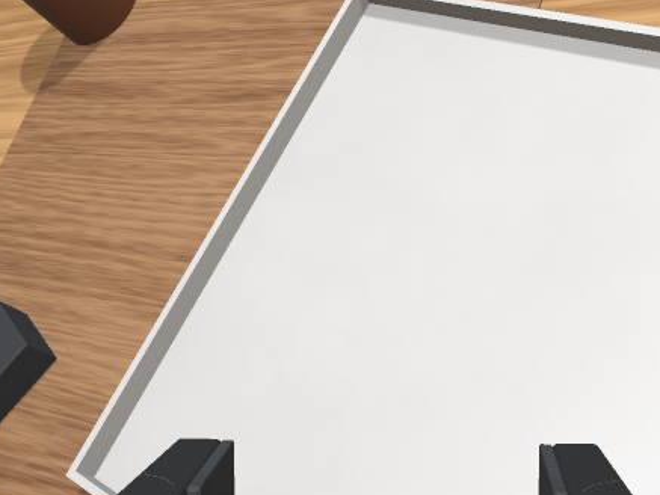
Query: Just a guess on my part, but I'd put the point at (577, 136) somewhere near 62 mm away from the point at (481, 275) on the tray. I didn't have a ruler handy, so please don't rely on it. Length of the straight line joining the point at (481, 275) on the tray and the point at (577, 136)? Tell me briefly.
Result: My estimate is 56 mm.
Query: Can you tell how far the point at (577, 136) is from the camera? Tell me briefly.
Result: 303 mm or so.
